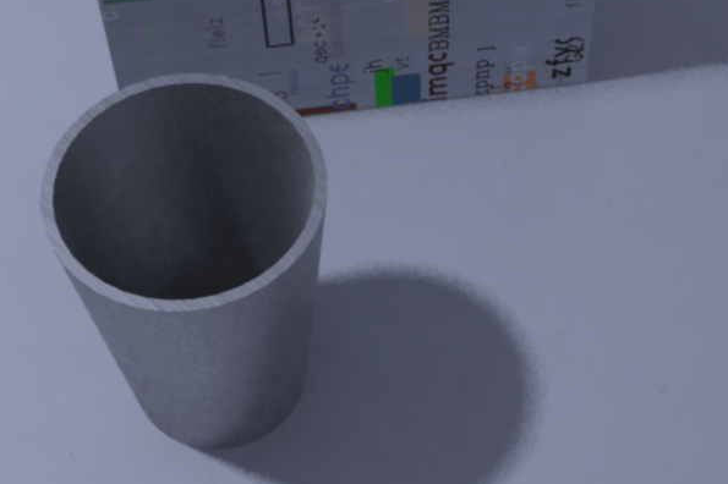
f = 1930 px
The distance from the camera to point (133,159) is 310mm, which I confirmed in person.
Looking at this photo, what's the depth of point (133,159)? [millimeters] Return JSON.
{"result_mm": 310}
